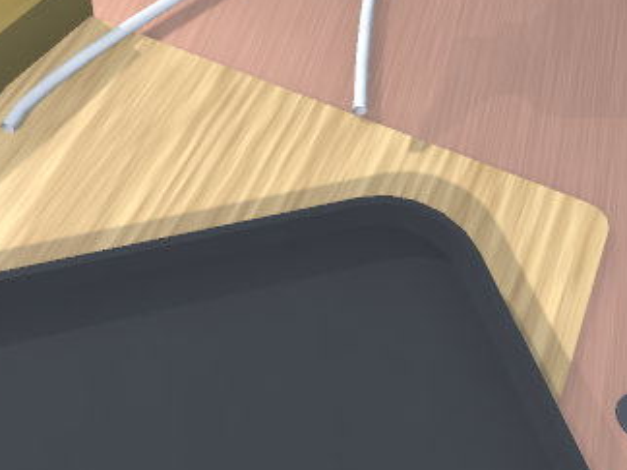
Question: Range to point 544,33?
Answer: It's about 44.1 centimetres away.

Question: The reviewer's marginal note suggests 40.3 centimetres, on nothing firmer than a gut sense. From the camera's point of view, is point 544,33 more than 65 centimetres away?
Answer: no

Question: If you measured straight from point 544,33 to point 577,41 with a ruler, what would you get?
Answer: Somewhere around 1.6 centimetres.

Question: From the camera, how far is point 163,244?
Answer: Estimated at 32.5 centimetres.

